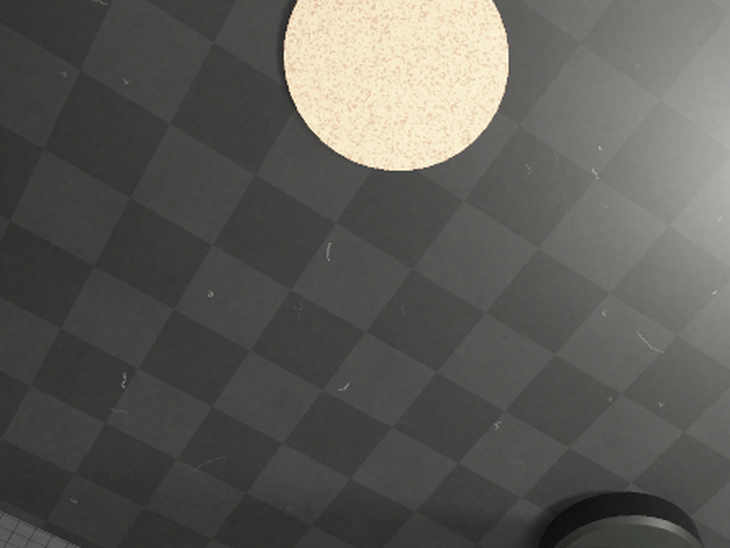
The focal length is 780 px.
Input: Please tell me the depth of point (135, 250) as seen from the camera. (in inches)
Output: 14.5
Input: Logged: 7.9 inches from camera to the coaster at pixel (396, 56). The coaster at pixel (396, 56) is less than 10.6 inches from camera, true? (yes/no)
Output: yes
